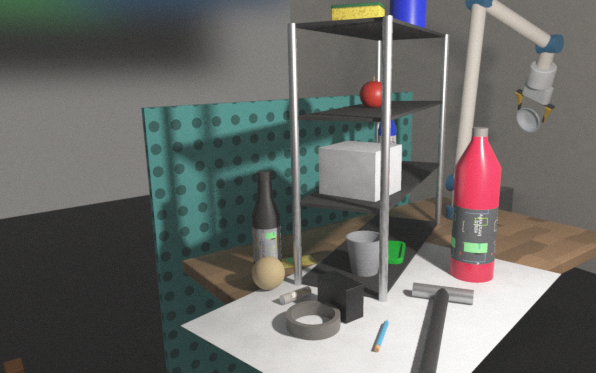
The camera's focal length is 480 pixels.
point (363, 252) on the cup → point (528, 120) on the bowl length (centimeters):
93.8
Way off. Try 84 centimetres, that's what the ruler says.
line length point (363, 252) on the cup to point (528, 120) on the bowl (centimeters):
84
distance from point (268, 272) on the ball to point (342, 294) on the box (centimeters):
15.6
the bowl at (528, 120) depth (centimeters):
142.8
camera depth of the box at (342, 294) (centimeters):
74.6
